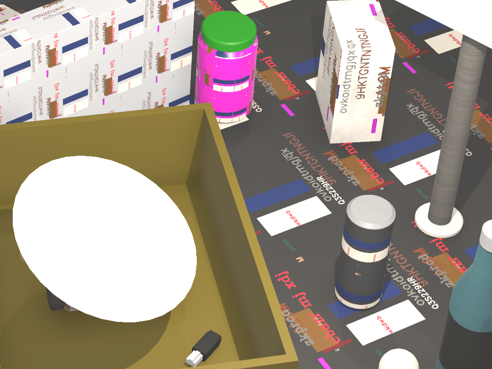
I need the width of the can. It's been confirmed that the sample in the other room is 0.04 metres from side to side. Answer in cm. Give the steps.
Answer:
Depth ~ 176.1 cm
Endpoints: (340, 248), (388, 255)
Size in the image = sqrt((388 - 340)**2 + (255 - 248)**2) = 49 px
Focal length ~ 1610 px
Real size = depth * size in the image / focal length = 176.1 * 49 / 1610 = 5.4 cm
